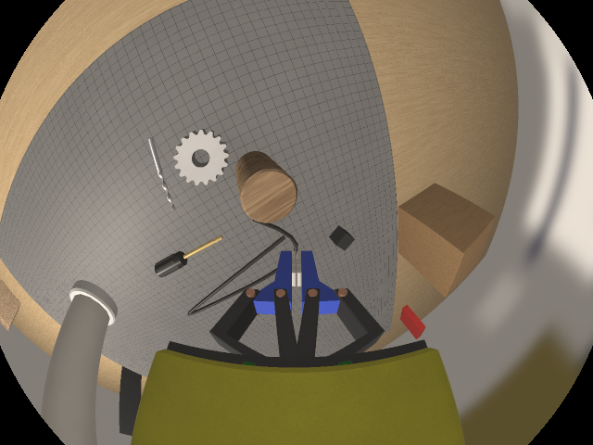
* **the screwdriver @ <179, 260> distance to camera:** 7.5 inches
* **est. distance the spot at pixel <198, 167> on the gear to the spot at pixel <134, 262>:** 6.1 inches
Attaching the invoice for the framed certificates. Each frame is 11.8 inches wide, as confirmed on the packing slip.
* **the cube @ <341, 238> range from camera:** 9.8 inches
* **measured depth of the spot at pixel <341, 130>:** 7.8 inches
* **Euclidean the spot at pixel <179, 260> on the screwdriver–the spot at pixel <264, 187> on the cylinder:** 5.5 inches
